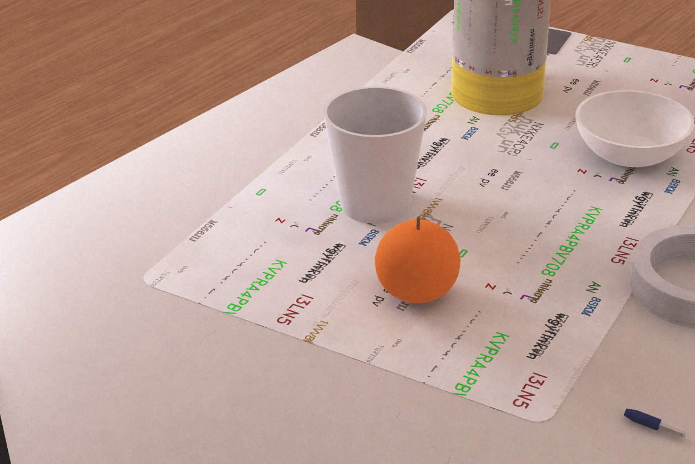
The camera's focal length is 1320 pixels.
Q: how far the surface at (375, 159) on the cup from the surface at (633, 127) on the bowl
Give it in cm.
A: 28.4 cm.
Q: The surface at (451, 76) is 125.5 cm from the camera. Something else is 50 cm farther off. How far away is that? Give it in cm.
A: 175.5 cm.
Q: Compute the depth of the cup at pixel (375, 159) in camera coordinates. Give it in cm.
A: 103.6 cm.
